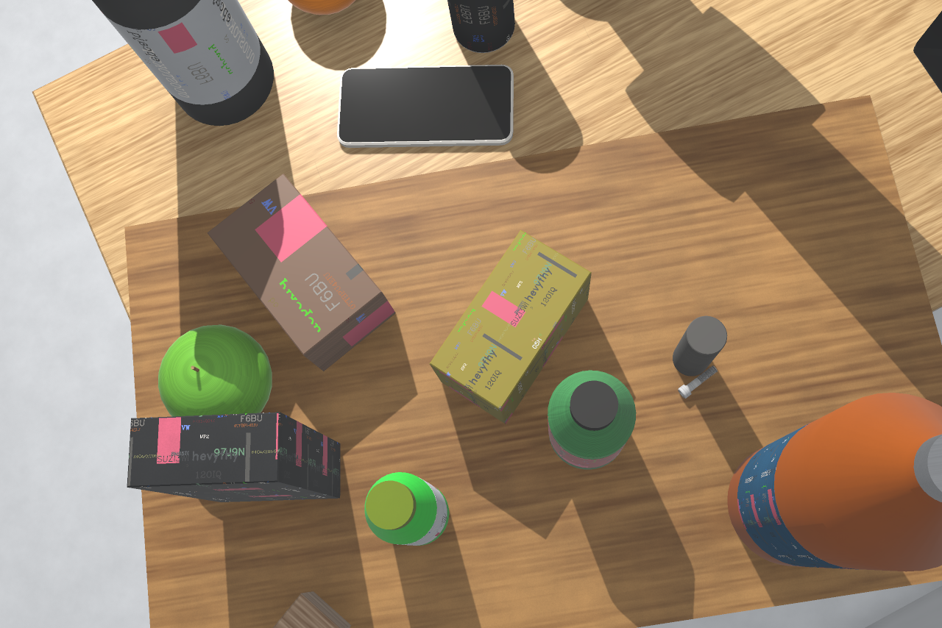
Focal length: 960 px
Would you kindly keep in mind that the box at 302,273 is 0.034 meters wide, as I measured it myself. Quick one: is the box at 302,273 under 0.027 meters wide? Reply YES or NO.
NO
